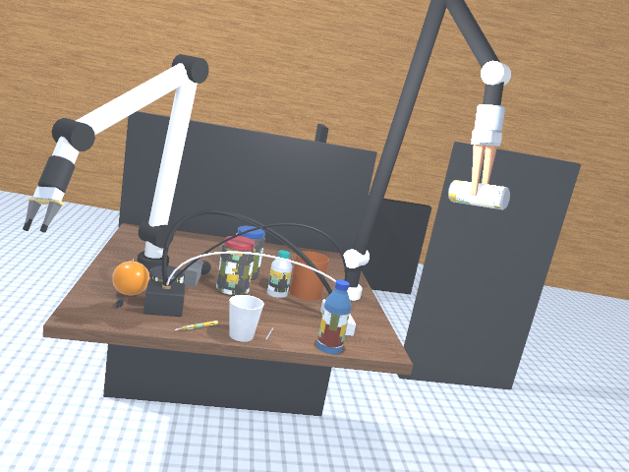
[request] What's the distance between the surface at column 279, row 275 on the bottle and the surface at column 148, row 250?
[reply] 0.36 m
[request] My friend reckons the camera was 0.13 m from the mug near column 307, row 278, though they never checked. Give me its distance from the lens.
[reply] 1.49 m
